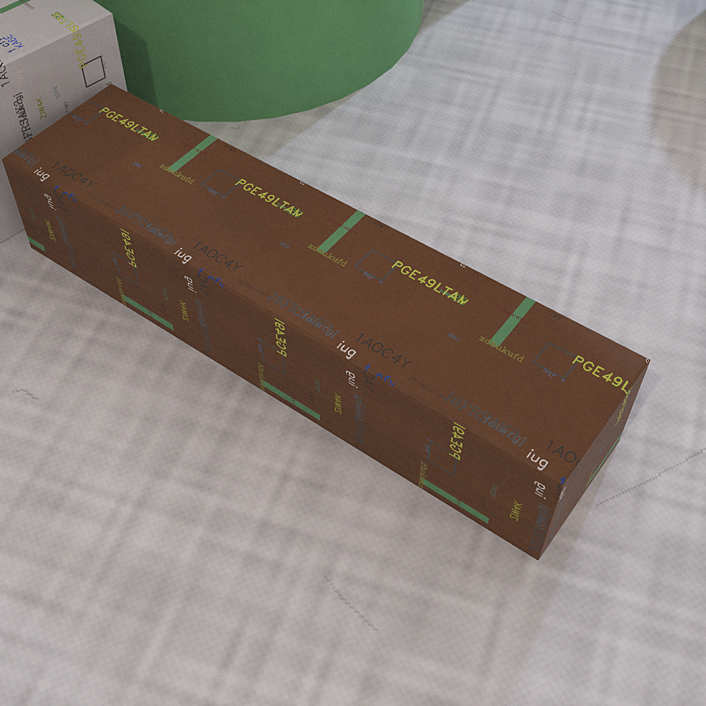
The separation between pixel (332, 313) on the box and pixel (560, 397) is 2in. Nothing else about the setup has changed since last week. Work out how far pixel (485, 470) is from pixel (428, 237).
Around 3.5in.

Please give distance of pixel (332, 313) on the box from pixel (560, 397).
2in.

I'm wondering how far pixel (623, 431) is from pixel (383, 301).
Around 2.6in.

